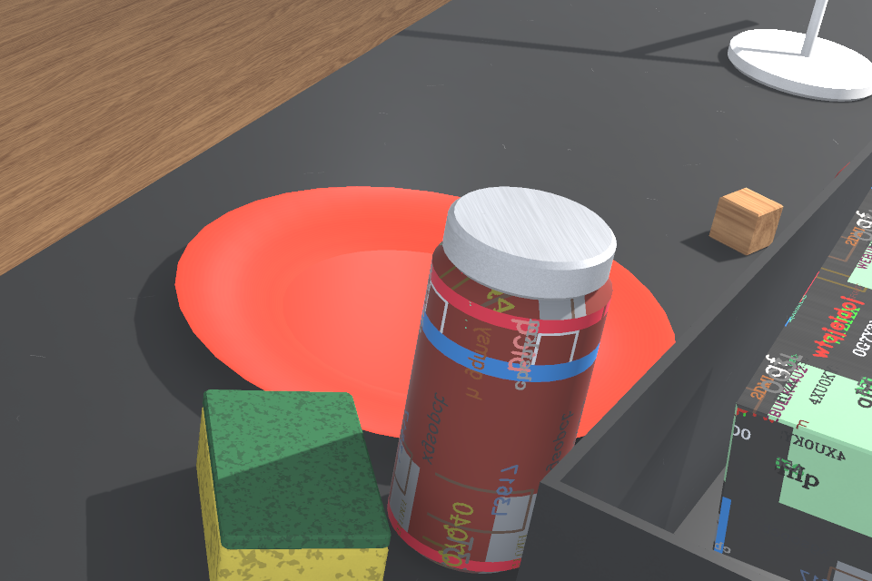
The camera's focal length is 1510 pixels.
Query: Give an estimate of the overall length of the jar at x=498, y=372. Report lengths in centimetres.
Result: Roughly 14.3cm
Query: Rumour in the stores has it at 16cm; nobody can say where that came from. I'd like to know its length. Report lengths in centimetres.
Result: Roughly 14.3cm
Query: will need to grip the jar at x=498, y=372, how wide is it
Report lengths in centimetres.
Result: Roughly 6.3cm
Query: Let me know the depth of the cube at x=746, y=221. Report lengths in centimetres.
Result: Roughly 84.6cm
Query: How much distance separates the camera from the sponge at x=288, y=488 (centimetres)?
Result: Roughly 53.9cm
